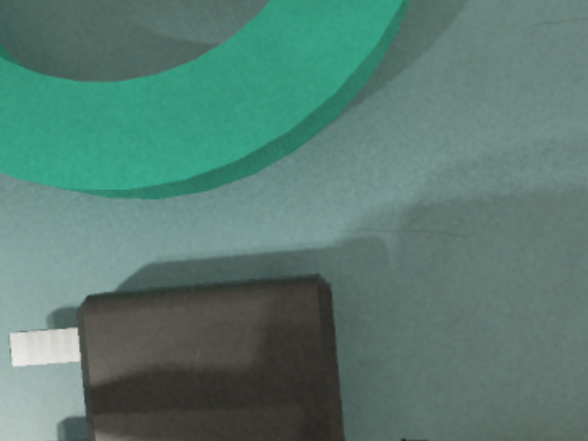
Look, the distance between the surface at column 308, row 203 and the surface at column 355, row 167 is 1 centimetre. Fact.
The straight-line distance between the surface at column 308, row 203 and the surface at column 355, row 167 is 1 centimetre.
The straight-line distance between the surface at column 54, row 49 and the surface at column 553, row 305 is 10 centimetres.
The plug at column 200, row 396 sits 12 centimetres from the camera.
